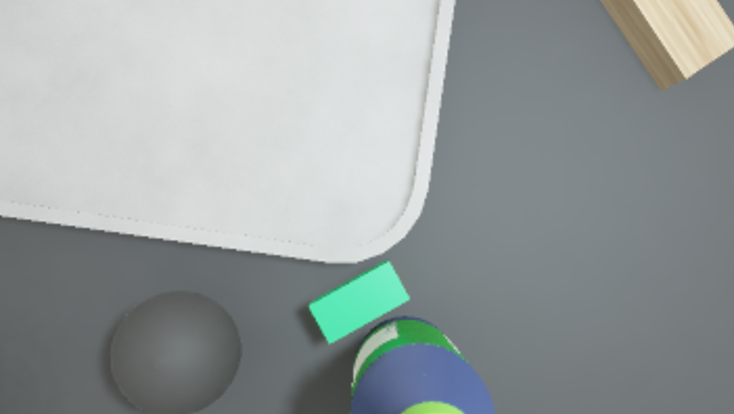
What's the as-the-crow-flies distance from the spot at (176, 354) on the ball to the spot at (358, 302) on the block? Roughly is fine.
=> around 3 inches
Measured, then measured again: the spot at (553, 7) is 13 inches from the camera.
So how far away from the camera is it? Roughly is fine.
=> 13 inches
